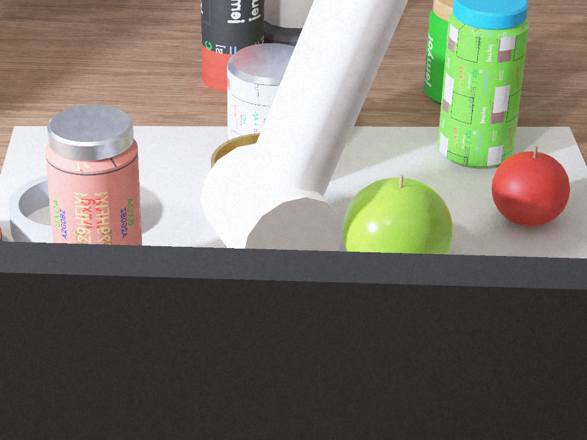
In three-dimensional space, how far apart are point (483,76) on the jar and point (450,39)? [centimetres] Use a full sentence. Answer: The 3D distance between point (483,76) on the jar and point (450,39) comes to 4.3 centimetres.
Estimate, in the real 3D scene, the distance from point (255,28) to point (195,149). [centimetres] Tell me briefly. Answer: Straight-line distance, point (255,28) to point (195,149): 14.9 centimetres.
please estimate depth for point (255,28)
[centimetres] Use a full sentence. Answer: Along the camera's viewing axis, point (255,28) is 130.4 centimetres out.
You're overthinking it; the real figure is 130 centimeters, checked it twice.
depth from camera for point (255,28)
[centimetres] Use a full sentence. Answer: The depth of point (255,28) is 130 centimetres.
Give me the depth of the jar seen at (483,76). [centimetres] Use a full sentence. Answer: The jar seen at (483,76) is at a depth of 115.4 centimetres.
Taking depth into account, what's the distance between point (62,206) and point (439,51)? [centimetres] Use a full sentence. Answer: The vector from point (62,206) to point (439,51) has a length of 46.6 centimetres.
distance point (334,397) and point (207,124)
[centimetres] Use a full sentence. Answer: Measured point to point, point (334,397) and point (207,124) are 77.6 centimetres apart.
